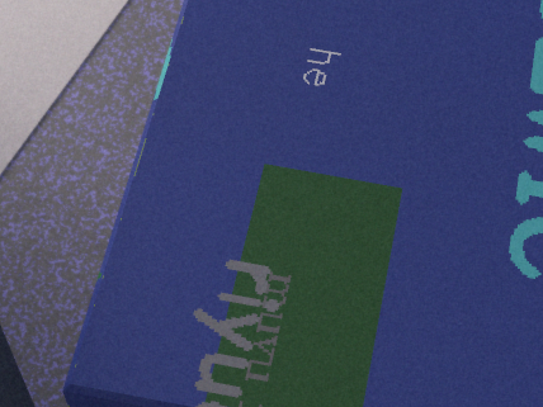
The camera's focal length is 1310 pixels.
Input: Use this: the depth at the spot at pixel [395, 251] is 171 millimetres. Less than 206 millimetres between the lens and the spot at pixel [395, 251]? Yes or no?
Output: Yes.
